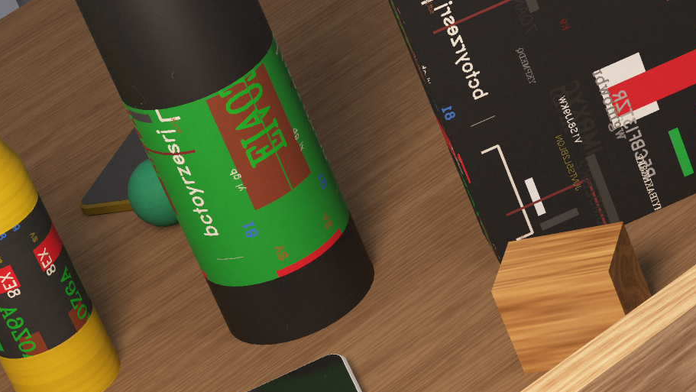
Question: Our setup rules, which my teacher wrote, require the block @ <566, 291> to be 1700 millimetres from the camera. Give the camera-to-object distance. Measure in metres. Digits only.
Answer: 1.42

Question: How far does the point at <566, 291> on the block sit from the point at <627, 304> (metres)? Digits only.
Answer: 0.03

